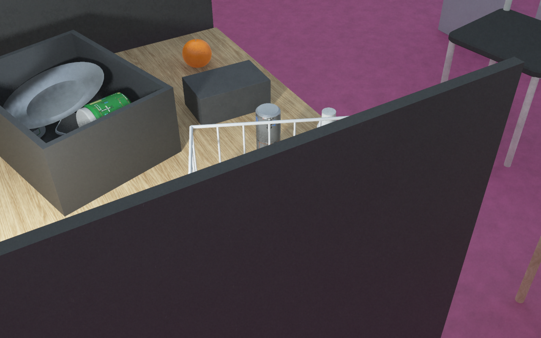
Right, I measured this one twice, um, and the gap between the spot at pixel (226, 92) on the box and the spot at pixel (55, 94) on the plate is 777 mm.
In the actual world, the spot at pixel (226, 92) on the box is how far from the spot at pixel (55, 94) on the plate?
777 mm.
